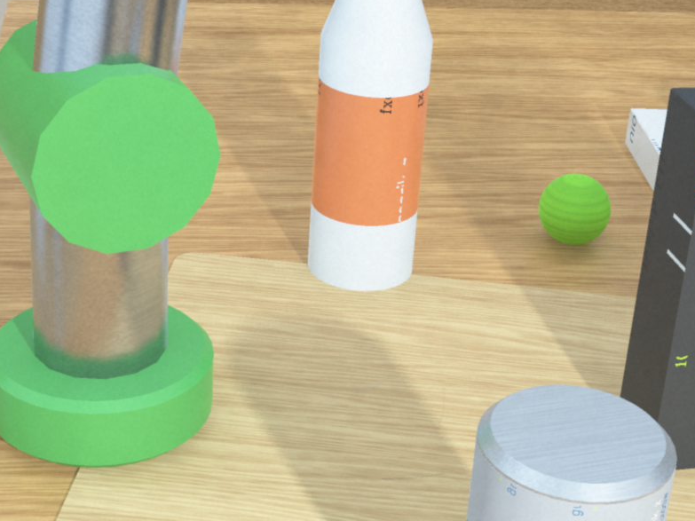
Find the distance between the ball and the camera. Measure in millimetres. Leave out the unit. 872
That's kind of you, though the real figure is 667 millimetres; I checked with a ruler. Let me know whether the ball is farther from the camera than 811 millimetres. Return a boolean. false
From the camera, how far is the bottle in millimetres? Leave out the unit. 596
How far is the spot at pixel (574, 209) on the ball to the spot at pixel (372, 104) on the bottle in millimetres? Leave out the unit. 124
